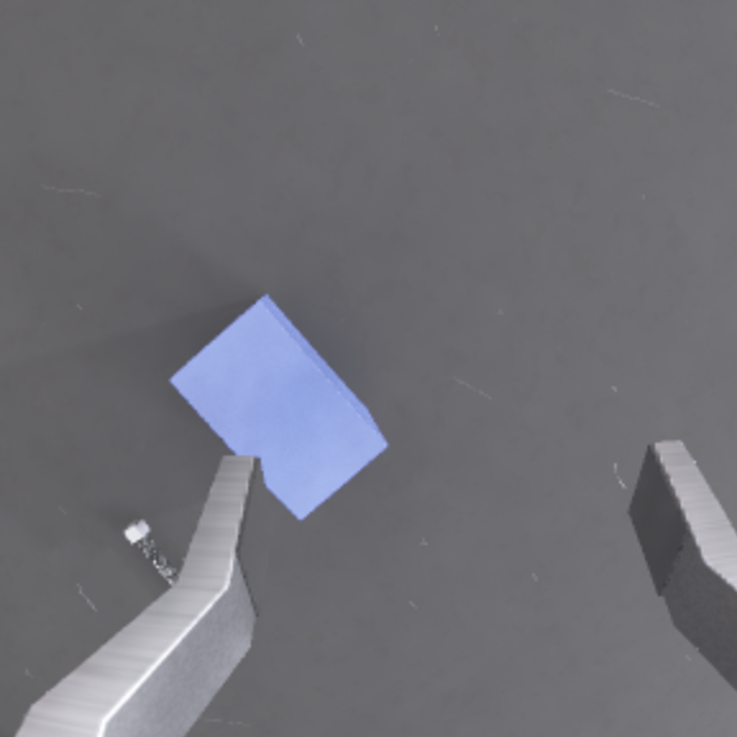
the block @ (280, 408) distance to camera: 25.8 centimetres
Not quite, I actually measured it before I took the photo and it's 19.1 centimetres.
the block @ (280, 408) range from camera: 19.1 centimetres
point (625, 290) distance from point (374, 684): 20.5 centimetres
